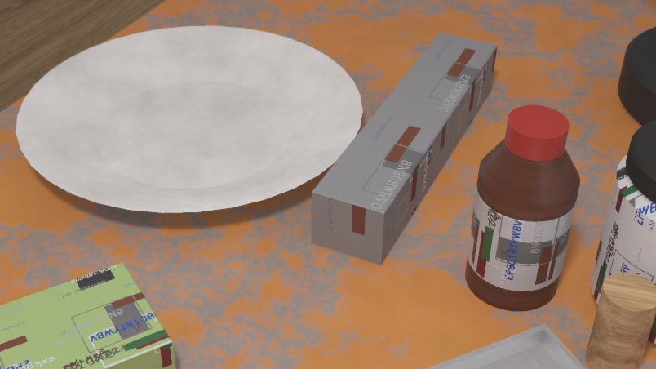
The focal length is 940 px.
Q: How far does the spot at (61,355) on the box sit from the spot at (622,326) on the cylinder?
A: About 26.1 centimetres.
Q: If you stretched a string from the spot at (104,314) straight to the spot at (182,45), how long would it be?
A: Just about 28.4 centimetres.
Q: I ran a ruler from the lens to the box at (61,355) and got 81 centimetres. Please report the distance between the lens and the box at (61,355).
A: I'll go with the given 81 centimetres.
